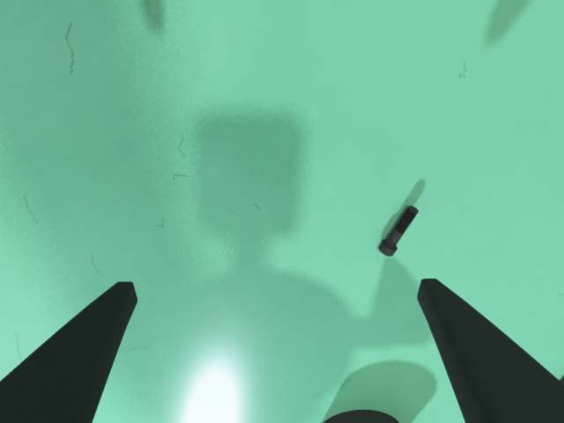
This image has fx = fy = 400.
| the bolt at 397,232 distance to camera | 14.6 cm |
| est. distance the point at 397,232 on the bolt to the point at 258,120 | 6.4 cm |
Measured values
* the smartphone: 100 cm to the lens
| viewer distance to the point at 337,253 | 15.7 cm |
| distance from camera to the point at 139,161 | 13.6 cm |
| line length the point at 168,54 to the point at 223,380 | 15.6 cm |
